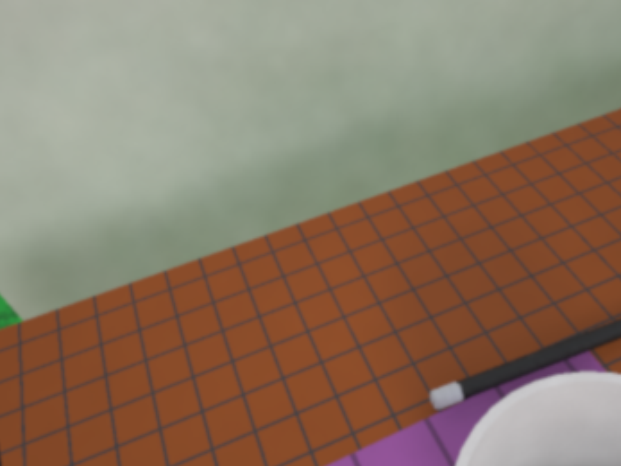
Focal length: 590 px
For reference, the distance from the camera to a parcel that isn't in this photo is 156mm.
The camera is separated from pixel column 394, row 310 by 329mm.
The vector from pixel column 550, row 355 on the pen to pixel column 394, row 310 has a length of 86mm.
